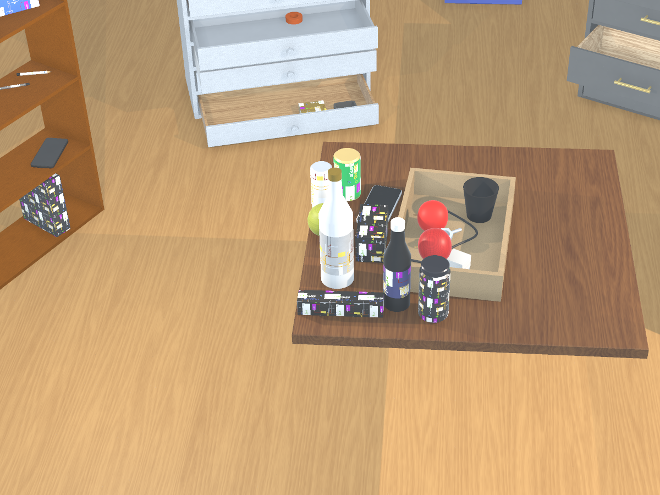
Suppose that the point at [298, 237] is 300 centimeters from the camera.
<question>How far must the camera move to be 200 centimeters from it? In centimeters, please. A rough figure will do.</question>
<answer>100</answer>
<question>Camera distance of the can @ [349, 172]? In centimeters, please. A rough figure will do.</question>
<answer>227</answer>
